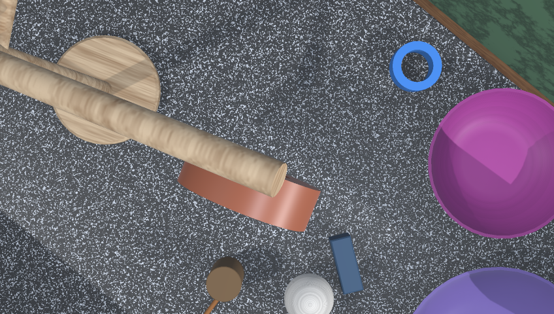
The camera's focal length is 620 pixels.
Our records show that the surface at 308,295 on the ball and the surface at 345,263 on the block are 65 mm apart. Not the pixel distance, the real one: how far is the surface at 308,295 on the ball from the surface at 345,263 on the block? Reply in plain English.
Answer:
The segment joining the surface at 308,295 on the ball and the surface at 345,263 on the block has a length of 65 mm.
